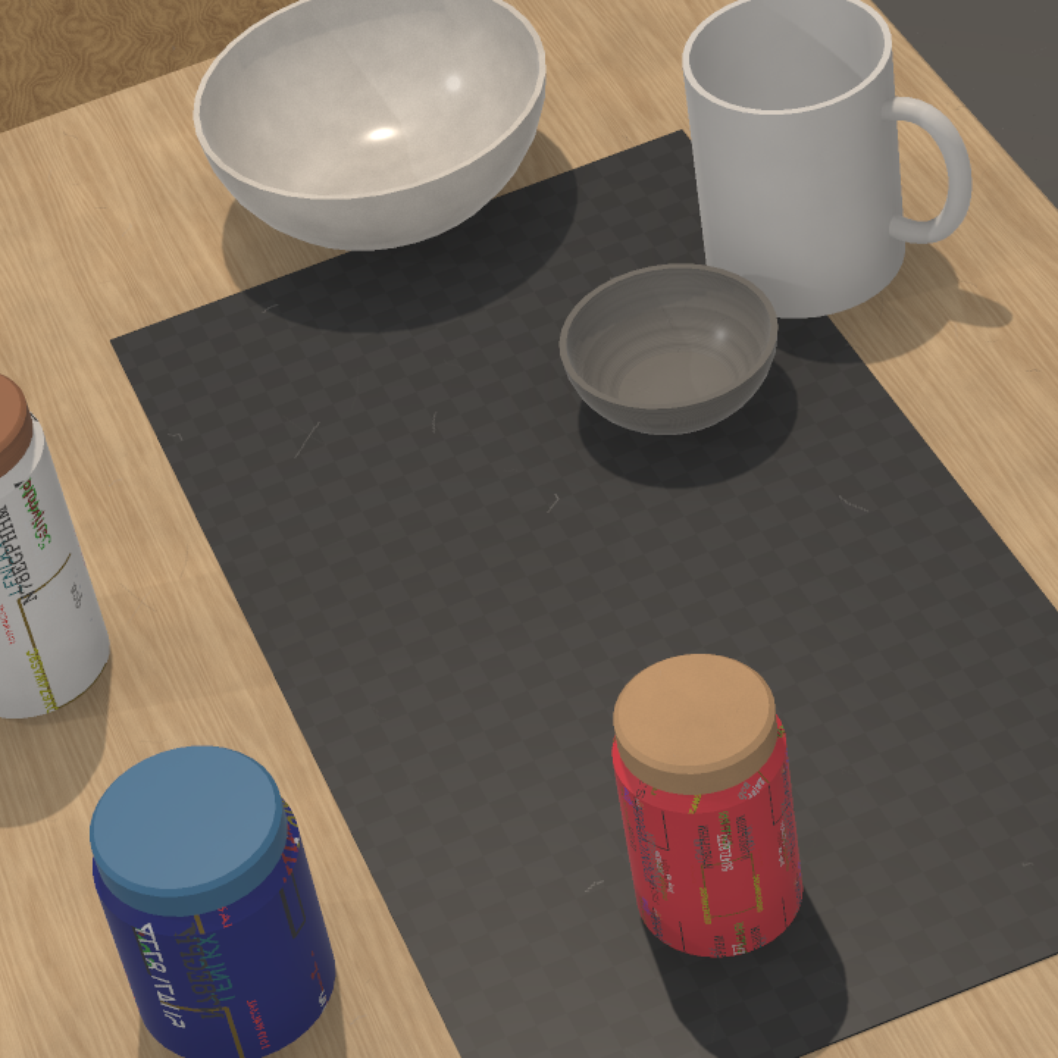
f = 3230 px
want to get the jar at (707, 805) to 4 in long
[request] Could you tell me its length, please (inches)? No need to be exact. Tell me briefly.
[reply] Roughly 5 in.
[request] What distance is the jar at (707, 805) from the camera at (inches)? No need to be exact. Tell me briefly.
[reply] Somewhere near 44 in.
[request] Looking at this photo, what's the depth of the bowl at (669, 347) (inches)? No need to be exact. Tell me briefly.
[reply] Around 56 in.
